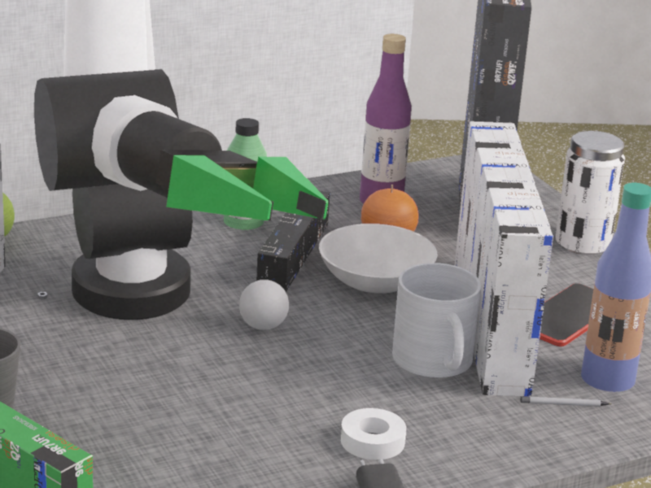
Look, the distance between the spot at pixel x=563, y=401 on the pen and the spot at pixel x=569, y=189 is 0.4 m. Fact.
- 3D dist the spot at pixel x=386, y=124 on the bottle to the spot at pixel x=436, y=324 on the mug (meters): 0.4
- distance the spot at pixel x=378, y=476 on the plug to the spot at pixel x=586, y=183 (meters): 0.6
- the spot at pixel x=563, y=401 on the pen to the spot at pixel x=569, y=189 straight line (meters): 0.4
